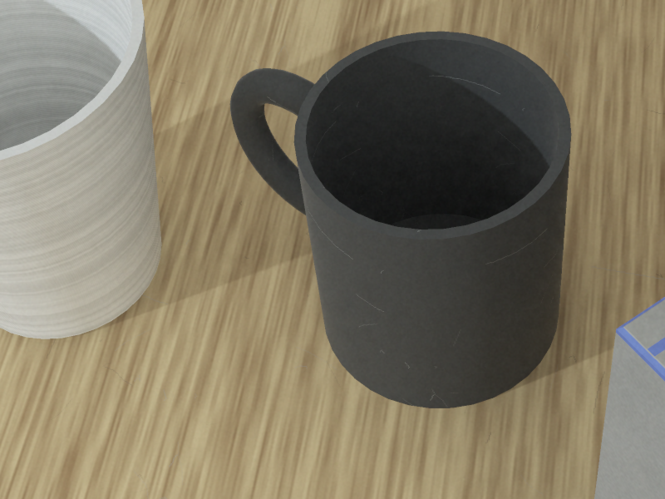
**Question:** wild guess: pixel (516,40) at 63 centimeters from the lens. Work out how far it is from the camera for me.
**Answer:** about 48.4 centimeters

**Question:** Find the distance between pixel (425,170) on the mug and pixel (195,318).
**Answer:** about 8.2 centimeters

